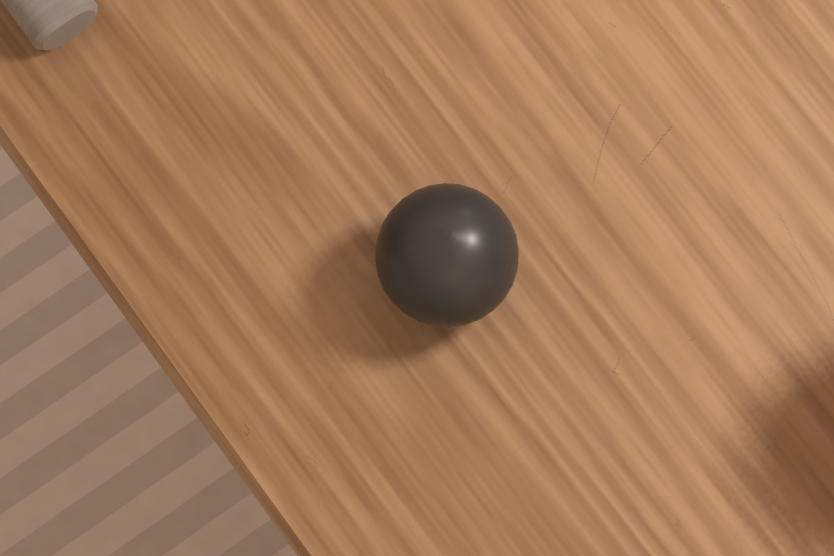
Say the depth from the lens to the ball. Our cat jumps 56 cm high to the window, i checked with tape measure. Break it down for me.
True size ~ 5.6 cm
Opposite edges: (396, 306), (498, 204)
Apparent size = sqrt((498 - 396)**2 + (306 - 204)**2) = 144 px
Focal length ~ 2940 px
Distance = focal length * true size / apparent size = 2940 * 5.6 / 144 = 114.3 cm
